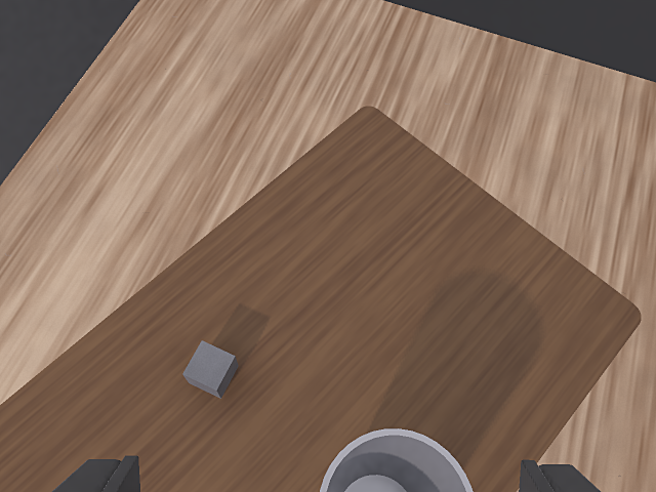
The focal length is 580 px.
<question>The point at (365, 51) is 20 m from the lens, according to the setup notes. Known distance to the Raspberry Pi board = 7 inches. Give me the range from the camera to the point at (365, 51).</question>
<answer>It looks closer to 19.5 inches, so I'd double-check that 20 m.</answer>
